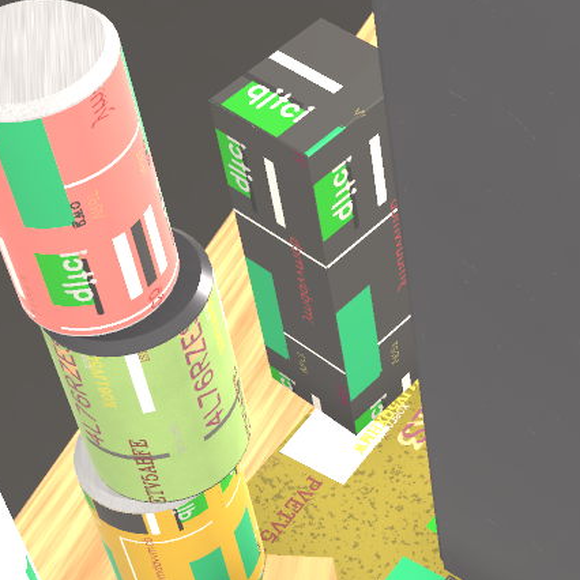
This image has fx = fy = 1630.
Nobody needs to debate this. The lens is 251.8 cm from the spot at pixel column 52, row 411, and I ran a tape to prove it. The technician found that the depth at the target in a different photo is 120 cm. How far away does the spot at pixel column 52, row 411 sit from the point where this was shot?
251.8 cm
